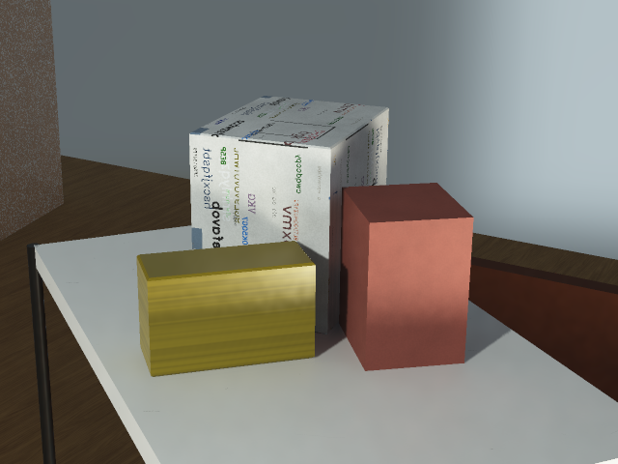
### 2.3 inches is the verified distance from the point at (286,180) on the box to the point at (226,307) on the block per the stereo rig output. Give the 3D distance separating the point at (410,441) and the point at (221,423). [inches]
2.6

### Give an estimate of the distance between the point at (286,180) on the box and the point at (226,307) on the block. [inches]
2.3

